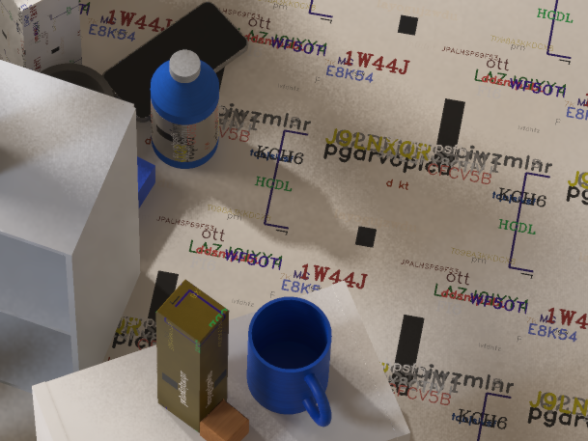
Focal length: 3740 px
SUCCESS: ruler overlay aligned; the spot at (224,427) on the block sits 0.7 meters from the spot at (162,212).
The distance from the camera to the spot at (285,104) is 4.8 meters.
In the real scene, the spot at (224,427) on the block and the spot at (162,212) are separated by 0.7 meters, point to point.
